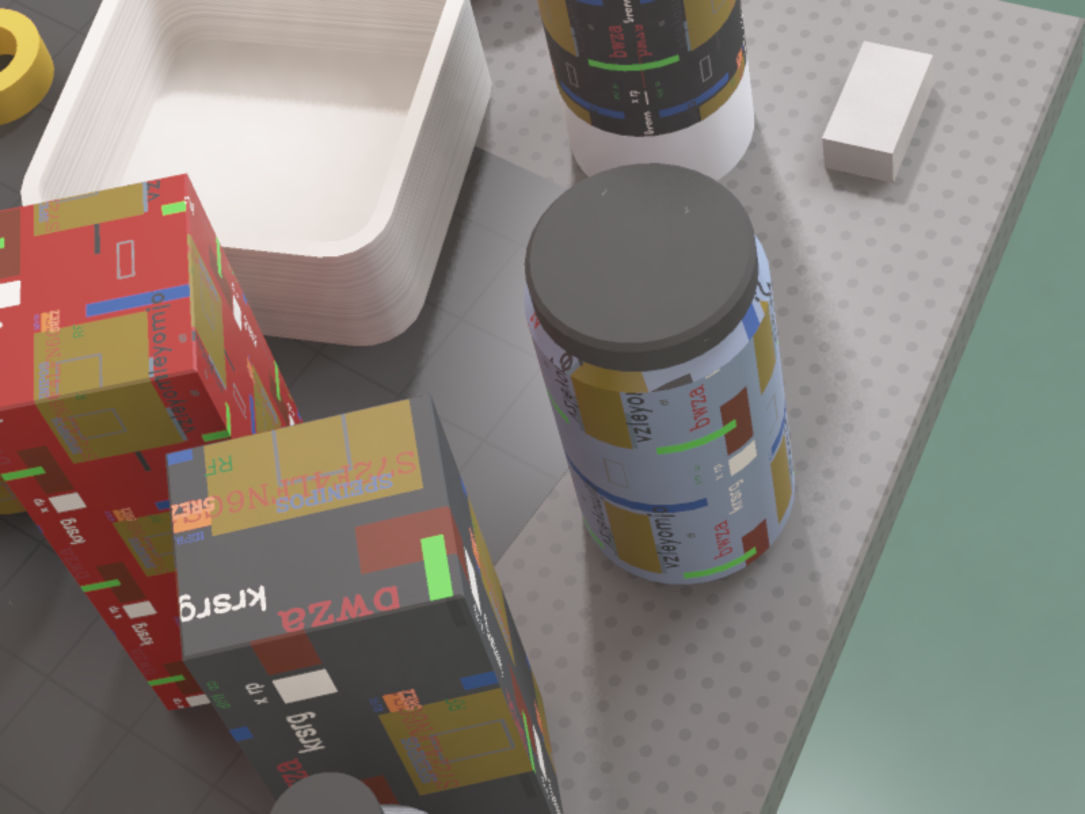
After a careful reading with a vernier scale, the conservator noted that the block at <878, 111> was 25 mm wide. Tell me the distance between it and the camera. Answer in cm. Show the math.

Actual span: about 2.5 cm (as stated)
Edge pixels: (840, 95), (916, 126)
Apparent span = sqrt((916 - 840)^2 + (126 - 95)^2) = 82 px
Focal length: about 2210 px
Depth = focal length * actual span / apparent span = 2210 * 2.5 / 82 = 67.4 cm
